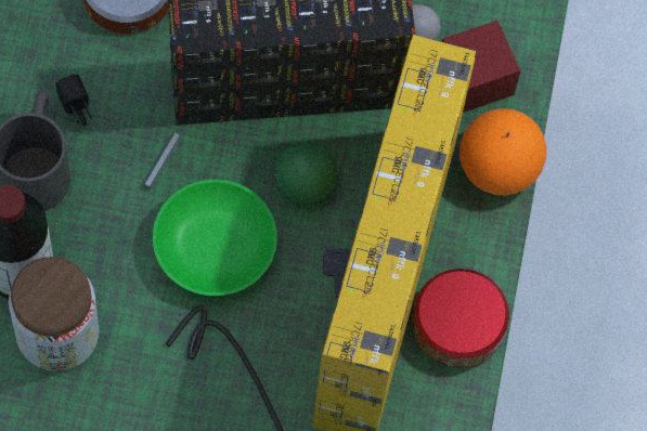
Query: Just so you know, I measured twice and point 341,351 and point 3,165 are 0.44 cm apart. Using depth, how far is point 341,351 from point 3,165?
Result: That 0.44 cm doesn't fit this picture. I'd estimate 0.44m.
